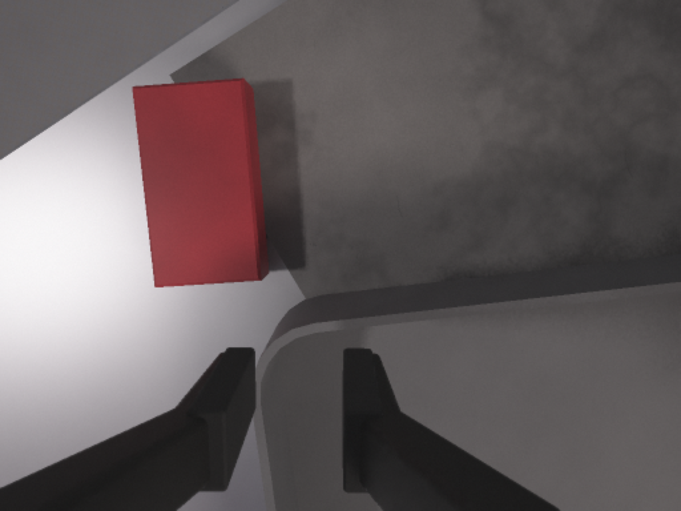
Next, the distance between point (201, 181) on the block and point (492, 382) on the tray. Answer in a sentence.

The distance from point (201, 181) on the block to point (492, 382) on the tray is 13.8 cm.

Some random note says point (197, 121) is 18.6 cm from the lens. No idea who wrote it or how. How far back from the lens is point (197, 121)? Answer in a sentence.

The distance from the camera to point (197, 121) is 18.1 cm.

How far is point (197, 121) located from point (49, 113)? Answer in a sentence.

Measured point to point, point (197, 121) and point (49, 113) are 111.1 cm apart.

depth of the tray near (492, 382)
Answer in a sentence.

The tray near (492, 382) is at a depth of 20.9 cm.

